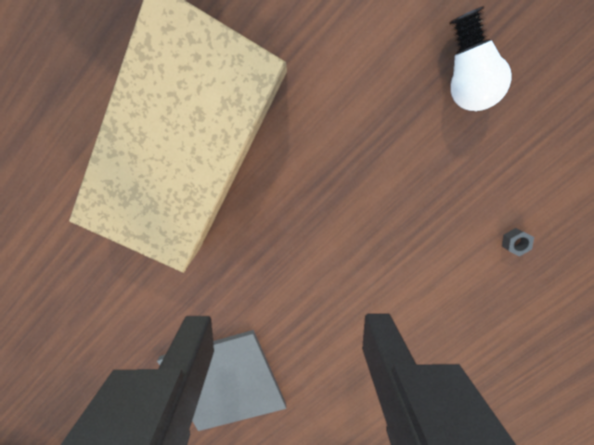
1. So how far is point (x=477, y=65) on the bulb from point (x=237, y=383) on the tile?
22cm
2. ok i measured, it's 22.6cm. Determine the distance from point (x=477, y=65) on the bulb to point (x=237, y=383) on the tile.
22.6cm
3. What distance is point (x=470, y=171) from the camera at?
17.3cm
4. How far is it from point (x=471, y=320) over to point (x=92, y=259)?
23.8cm
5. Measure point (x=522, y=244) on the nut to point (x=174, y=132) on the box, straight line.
19.7cm
